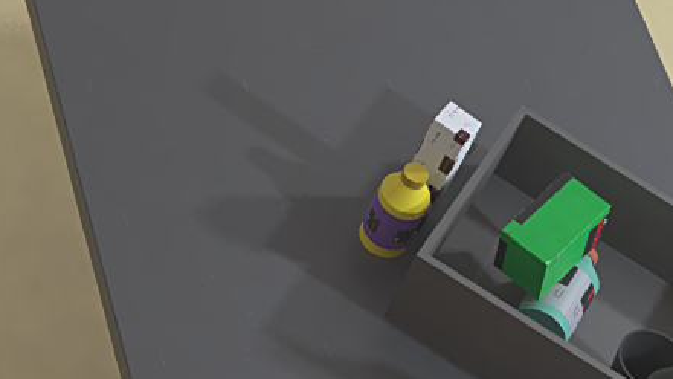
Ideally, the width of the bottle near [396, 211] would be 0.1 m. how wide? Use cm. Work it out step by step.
Depth ≈ 266.7 cm
Opposite edges: (374, 197), (419, 220)
Size in pixels = sqrt((419 - 374)^2 + (220 - 197)^2) = 51 px
Focal length ≈ 2280 px
Real size = depth * size in pixels / focal length = 266.7 * 51 / 2280 = 6.0 cm
